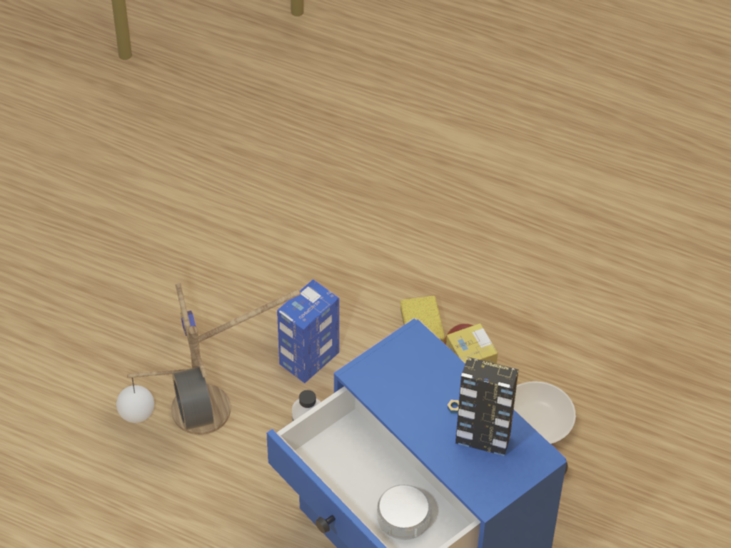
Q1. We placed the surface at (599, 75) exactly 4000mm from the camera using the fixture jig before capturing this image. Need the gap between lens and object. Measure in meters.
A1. 4

